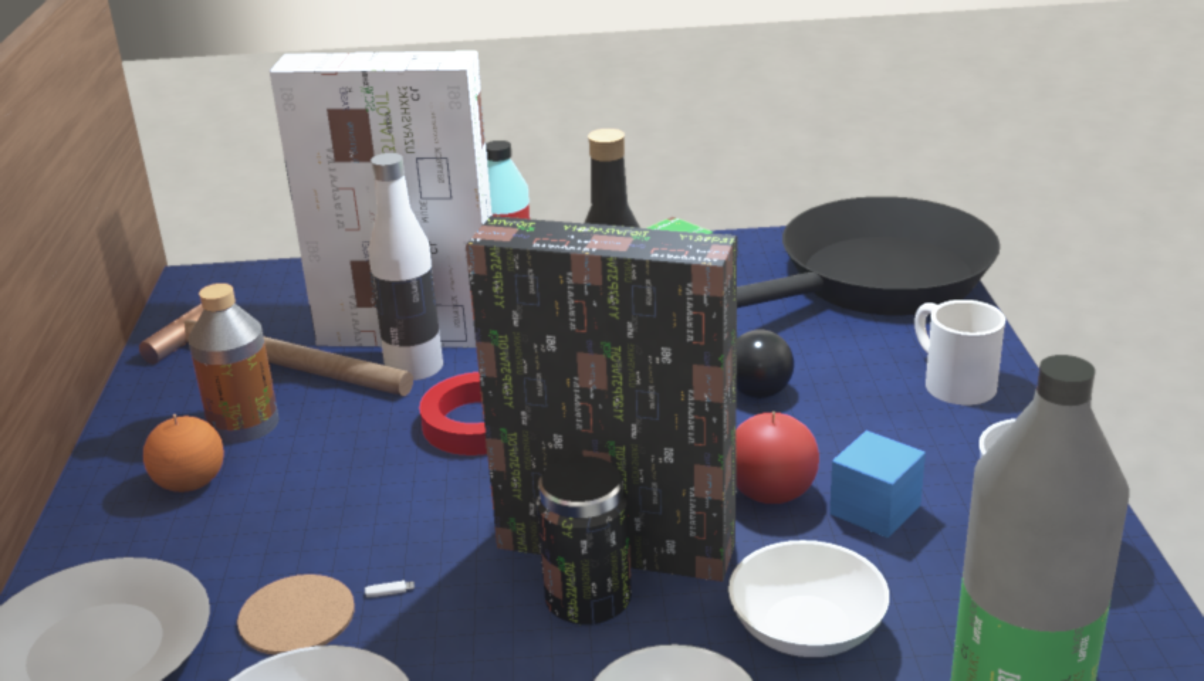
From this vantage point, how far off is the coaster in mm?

About 1075 mm.

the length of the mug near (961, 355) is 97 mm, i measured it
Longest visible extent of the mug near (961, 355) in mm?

97 mm.

